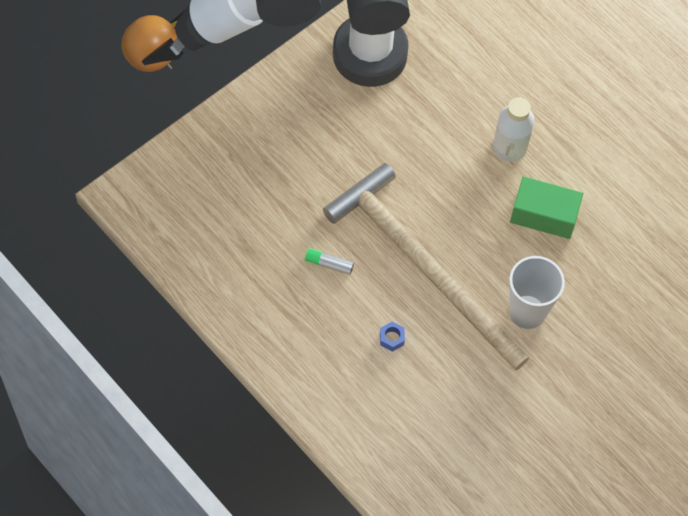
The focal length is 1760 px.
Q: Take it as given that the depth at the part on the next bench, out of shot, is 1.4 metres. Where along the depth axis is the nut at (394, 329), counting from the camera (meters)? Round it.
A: Approximately 2.3 metres
